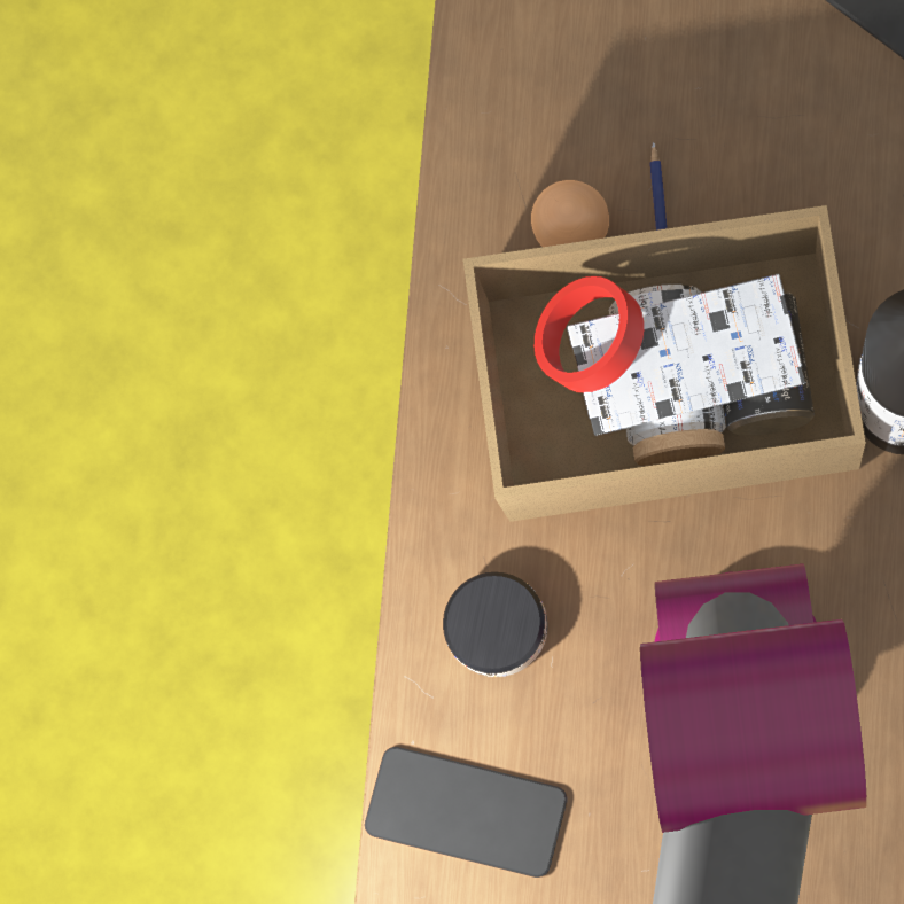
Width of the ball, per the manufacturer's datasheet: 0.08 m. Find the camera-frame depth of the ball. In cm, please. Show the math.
Physical size ≈ 8.0 cm (your figure)
Opposite edges: (531, 217), (606, 206)
Apparent size = √((606 − 531)² + (217 − 206)²) = 76 px
Focal length ≈ 2400 px
Depth = focal length × physical size / apparent size = 2400 × 8.0 / 76 = 252.6 cm
